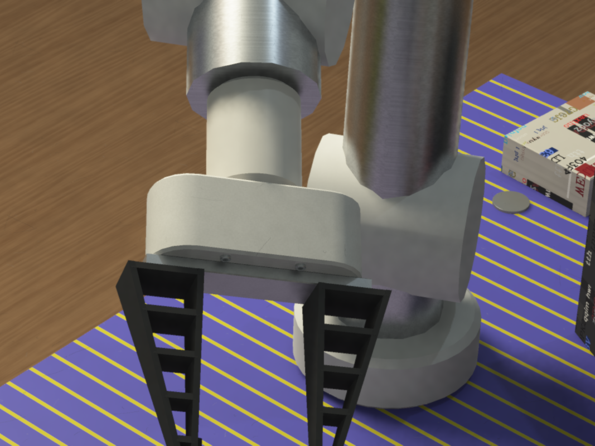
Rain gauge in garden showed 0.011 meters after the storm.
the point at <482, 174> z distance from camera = 1.2 meters
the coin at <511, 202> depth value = 1.4 meters
